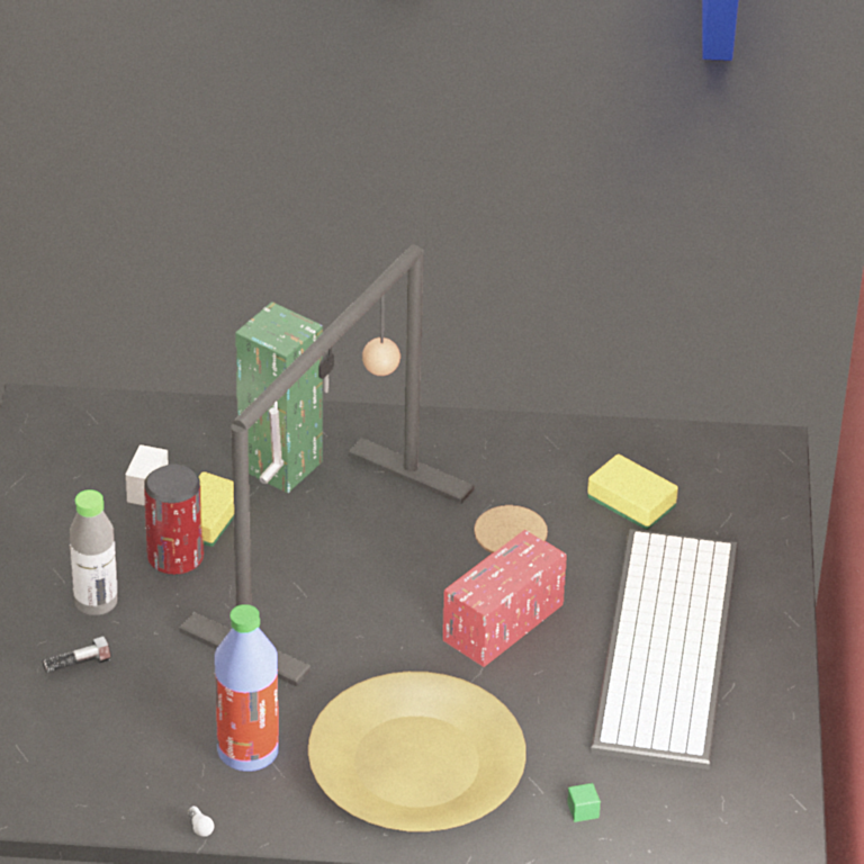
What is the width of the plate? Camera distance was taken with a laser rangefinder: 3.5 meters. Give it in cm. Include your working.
Depth ≈ 350.0 cm (from the question)
Edges: (308, 751), (524, 751)
Size in the image = 524 − 308 = 216 px
Focal length ≈ 3220 px
Real size = depth × size in the image / focal length = 350.0 × 216 / 3220 = 23.5 cm
